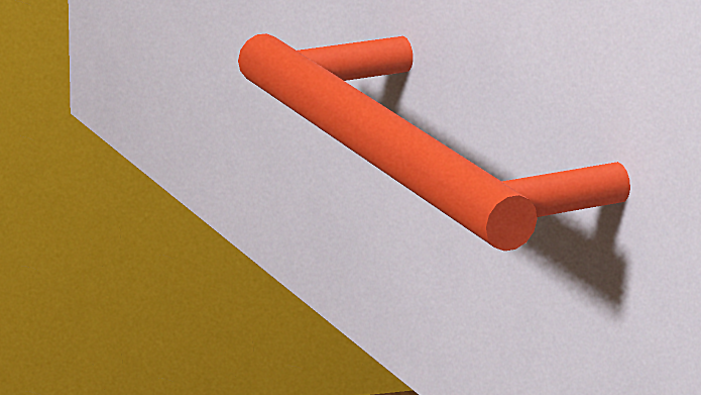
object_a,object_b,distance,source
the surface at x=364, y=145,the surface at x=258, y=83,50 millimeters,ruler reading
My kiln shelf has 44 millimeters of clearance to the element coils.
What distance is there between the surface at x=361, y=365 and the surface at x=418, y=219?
810 millimeters
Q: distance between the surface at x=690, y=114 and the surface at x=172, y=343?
894 millimeters
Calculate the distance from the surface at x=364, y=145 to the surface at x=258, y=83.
50 millimeters
